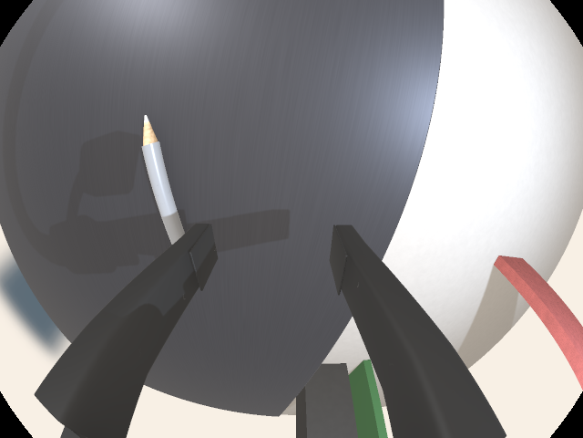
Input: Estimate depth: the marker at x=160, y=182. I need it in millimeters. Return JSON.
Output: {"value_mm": 120}
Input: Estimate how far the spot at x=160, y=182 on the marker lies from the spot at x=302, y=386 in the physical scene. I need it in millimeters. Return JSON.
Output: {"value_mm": 385}
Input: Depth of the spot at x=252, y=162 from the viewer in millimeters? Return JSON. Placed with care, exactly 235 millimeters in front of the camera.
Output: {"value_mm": 235}
